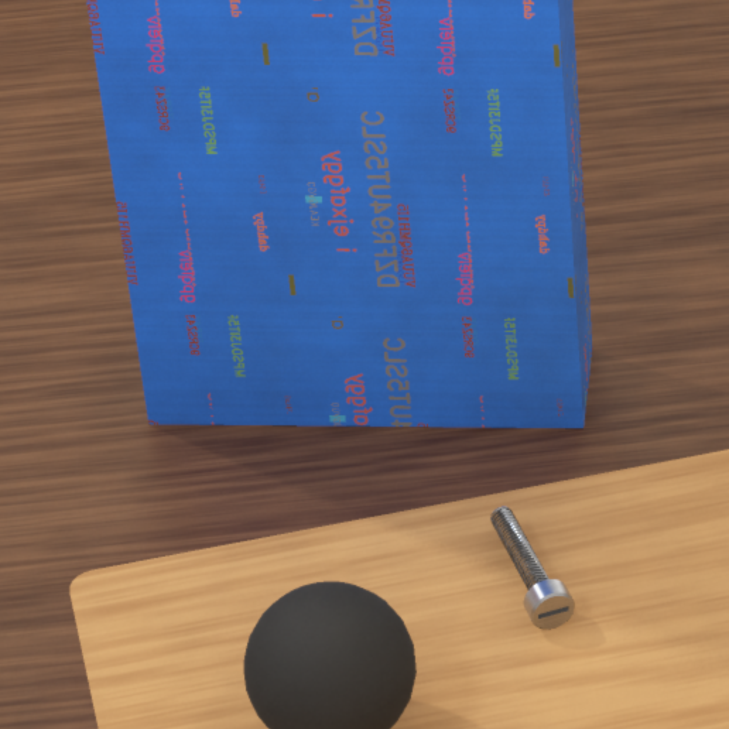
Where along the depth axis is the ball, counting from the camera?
Roughly 5 ft.
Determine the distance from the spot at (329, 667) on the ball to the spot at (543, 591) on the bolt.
They're about 0.4 ft apart.
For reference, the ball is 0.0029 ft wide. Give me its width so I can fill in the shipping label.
Roughly 0.2 ft. The 0.0029 ft figure must have the wrong number or unit.
